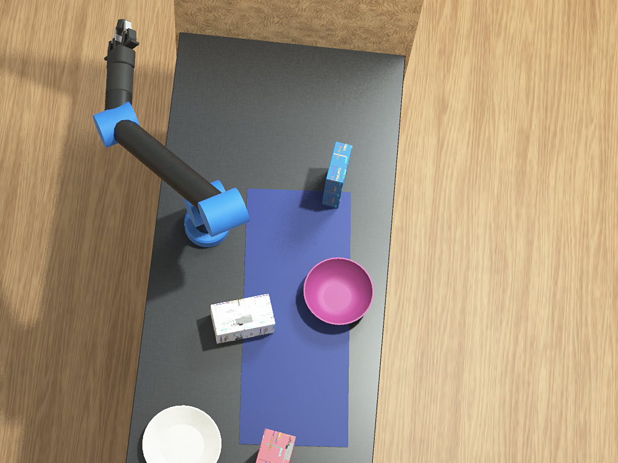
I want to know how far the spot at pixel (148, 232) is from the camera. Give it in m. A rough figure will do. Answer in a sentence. The distance between the lens and the spot at pixel (148, 232) is 4.7 meters.
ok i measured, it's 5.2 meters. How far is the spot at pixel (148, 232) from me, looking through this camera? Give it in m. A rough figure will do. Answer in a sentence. The distance between the lens and the spot at pixel (148, 232) is 5.2 meters.
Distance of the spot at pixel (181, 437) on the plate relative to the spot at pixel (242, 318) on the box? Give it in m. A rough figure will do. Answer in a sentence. The segment joining the spot at pixel (242, 318) on the box and the spot at pixel (181, 437) on the plate has a length of 0.3 meters.
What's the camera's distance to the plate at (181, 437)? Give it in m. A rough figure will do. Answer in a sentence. The plate at (181, 437) has a depth from the camera of 4.3 meters.
